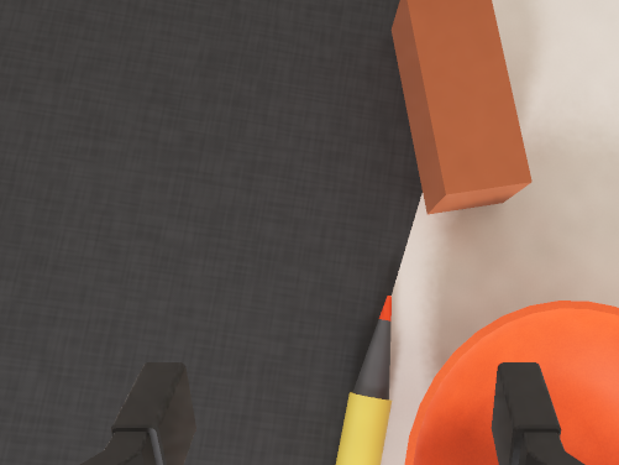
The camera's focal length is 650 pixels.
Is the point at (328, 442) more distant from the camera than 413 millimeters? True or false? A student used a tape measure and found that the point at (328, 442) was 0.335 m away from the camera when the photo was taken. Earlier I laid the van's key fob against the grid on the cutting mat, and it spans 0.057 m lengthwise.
False

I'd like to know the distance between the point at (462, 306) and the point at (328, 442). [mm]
About 101 millimeters

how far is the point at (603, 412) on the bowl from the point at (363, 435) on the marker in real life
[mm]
About 132 millimeters

